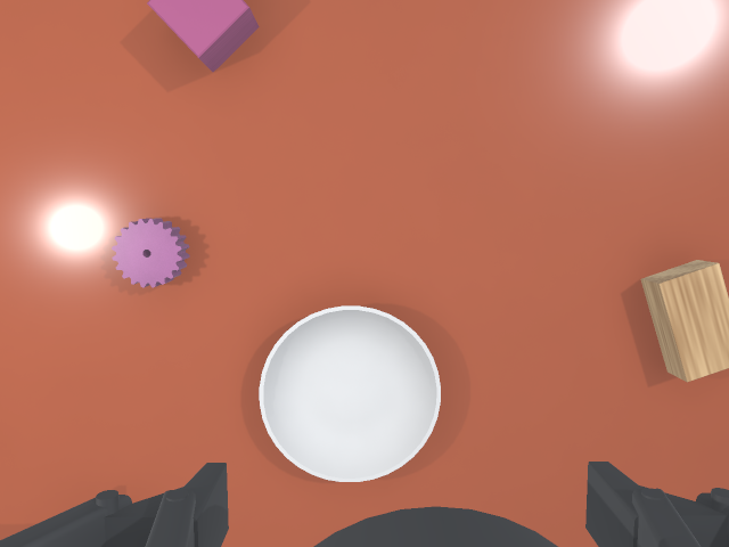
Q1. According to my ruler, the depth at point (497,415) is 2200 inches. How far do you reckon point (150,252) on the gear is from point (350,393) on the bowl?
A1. 7.1 inches

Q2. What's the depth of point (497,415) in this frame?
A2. That 2200 inches doesn't fit this picture. I'd estimate 18.7 inches.

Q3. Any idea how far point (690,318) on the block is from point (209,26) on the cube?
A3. 15.4 inches

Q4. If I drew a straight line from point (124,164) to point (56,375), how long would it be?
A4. 6.6 inches

